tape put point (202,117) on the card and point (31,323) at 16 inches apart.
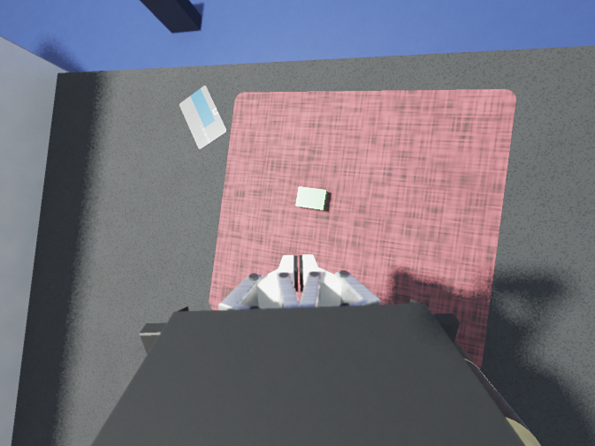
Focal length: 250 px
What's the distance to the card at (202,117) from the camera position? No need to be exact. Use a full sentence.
The camera is separated from the card at (202,117) by 12 inches.
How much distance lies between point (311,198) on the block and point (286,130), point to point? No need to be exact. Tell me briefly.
Straight-line distance, point (311,198) on the block to point (286,130): 3 inches.
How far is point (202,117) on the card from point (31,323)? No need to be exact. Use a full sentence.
The straight-line distance between point (202,117) on the card and point (31,323) is 16 inches.
